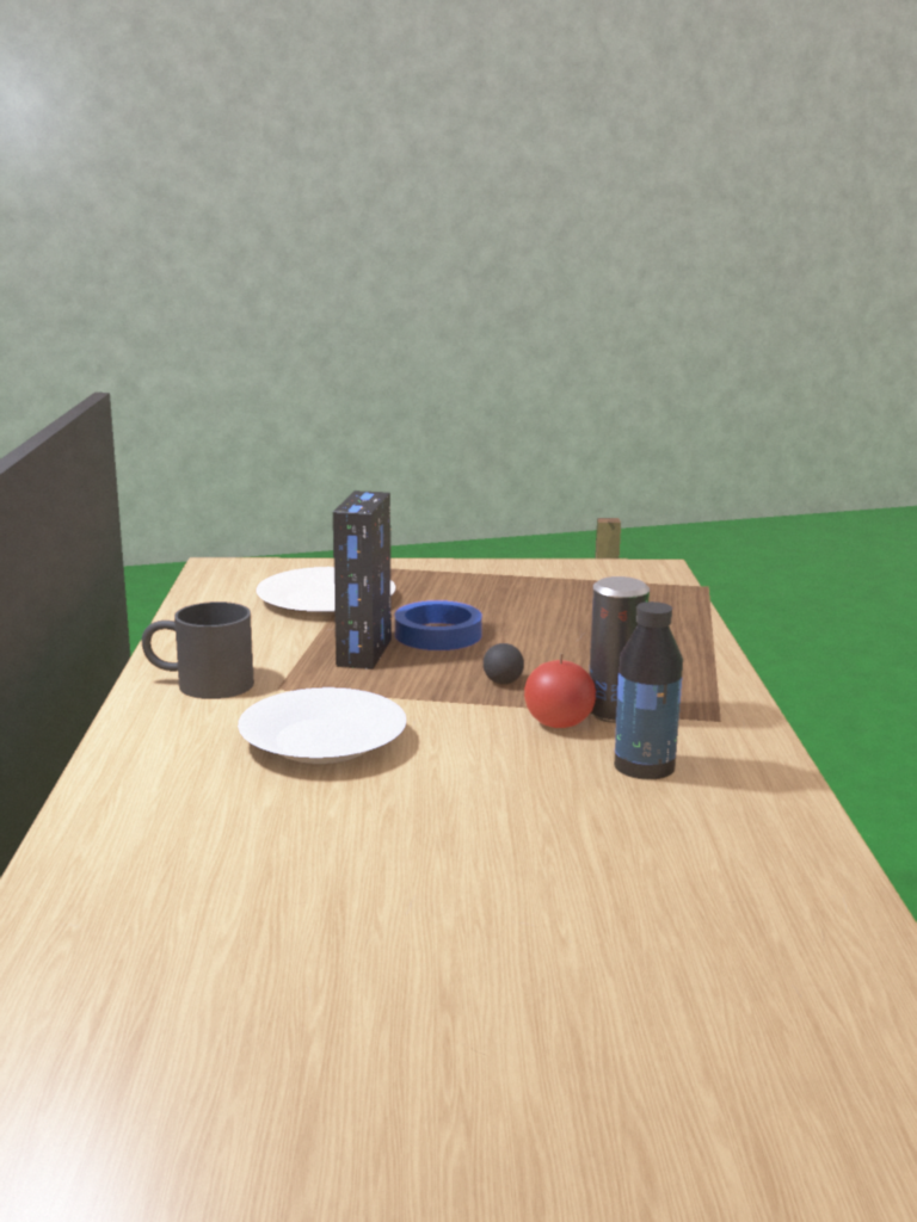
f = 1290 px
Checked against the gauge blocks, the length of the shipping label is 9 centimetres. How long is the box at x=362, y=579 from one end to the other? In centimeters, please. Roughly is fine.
19 centimetres.
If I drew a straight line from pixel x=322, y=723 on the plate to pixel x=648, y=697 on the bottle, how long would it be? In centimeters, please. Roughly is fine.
32 centimetres.
